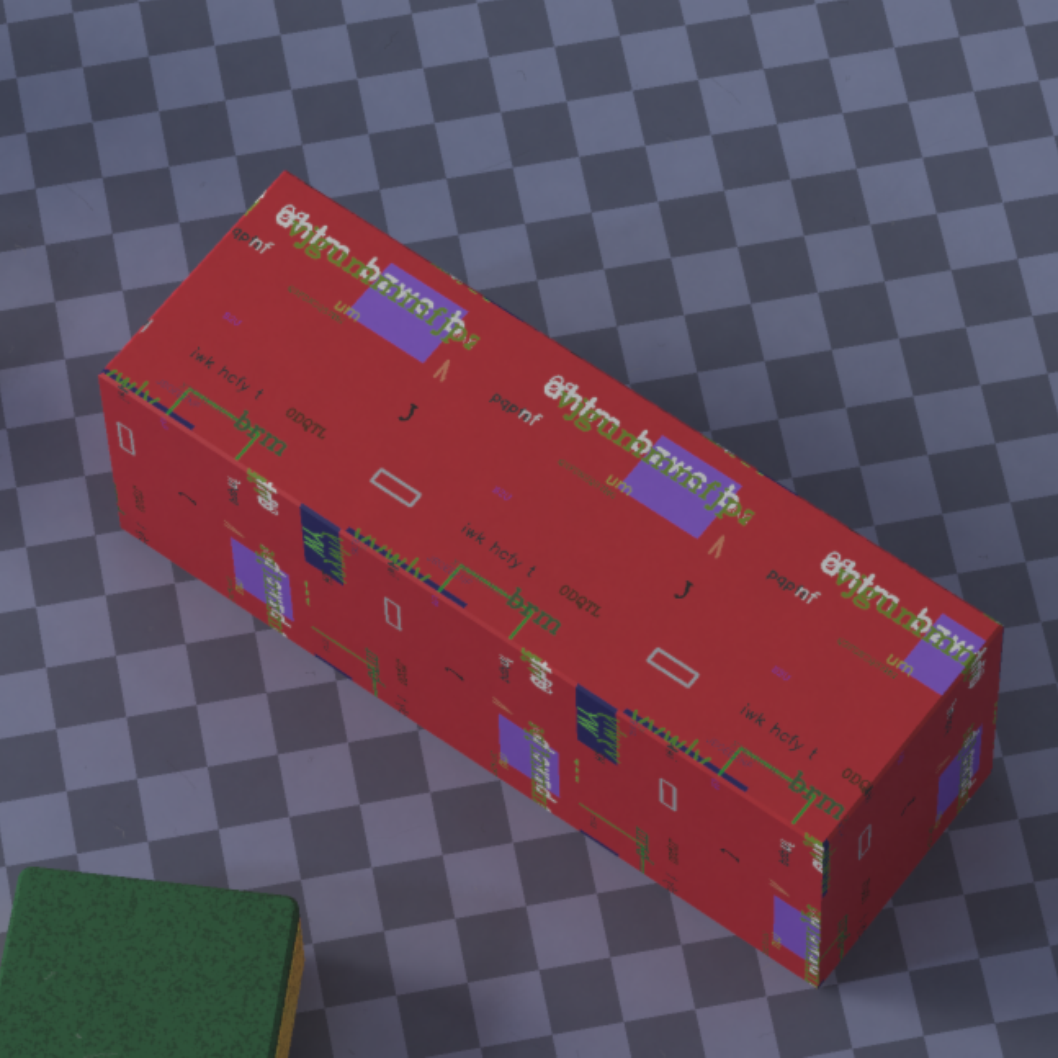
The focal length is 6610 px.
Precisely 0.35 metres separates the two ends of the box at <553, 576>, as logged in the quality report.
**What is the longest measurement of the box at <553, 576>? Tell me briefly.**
Along its longest axis, the box at <553, 576> measures 0.35 metres.

